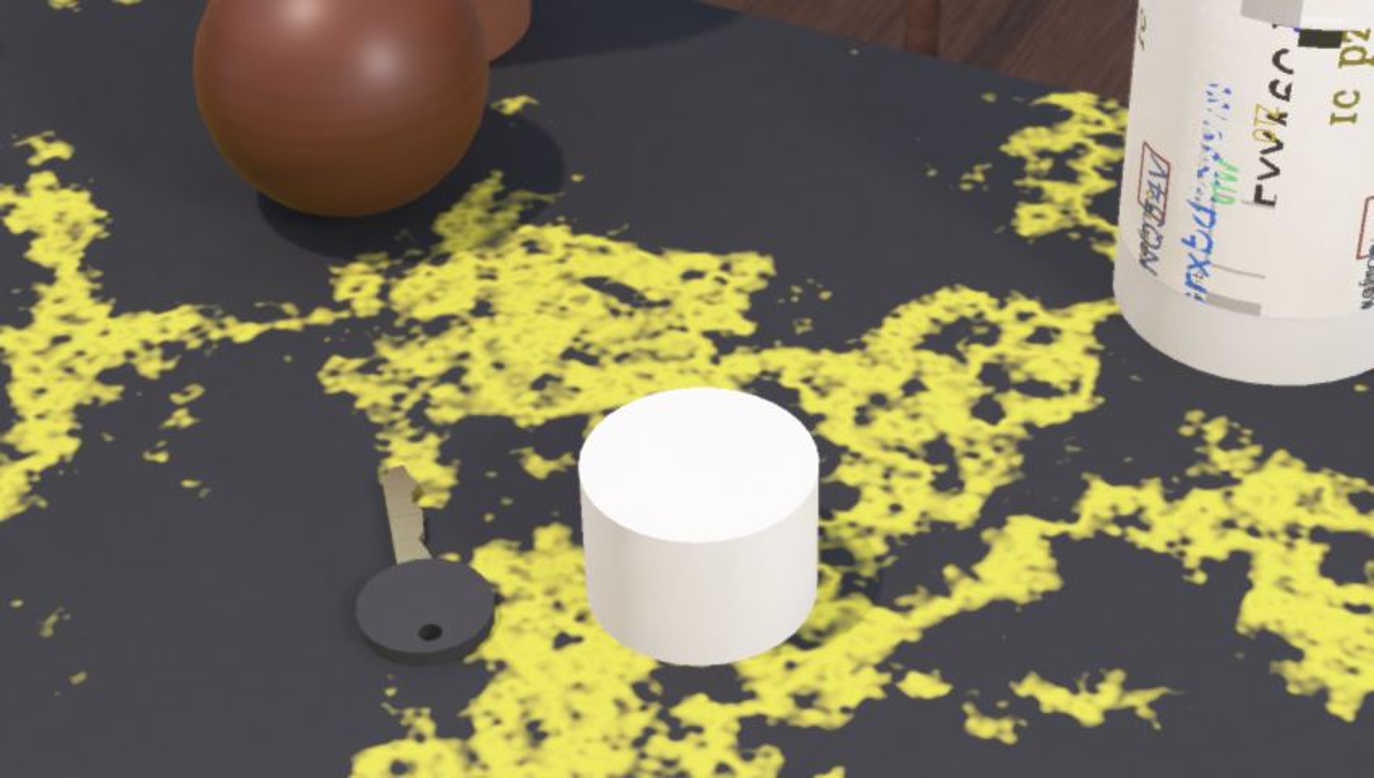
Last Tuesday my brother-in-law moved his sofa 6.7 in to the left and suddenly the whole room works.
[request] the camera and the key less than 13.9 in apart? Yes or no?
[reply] no
